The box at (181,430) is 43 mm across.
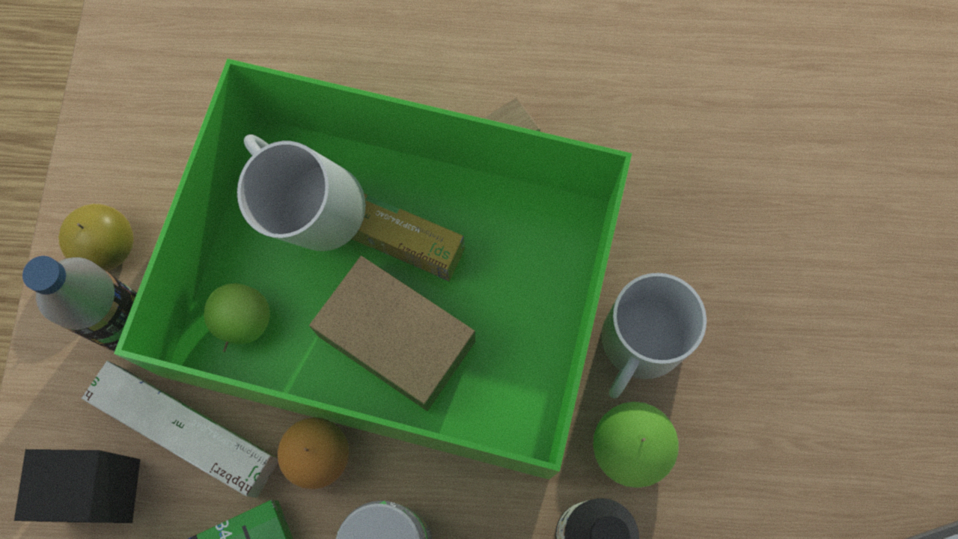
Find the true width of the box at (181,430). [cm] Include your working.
True span ≈ 4.3 cm (given)
There's nothing to calculate: the width is 4.3 cm.
